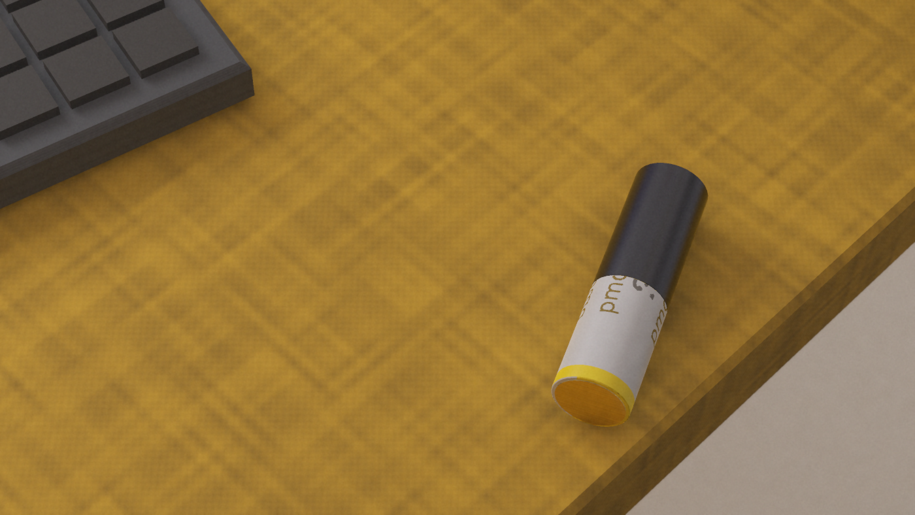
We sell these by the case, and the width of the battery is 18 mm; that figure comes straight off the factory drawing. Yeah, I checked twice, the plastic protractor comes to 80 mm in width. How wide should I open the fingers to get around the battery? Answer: 18 mm
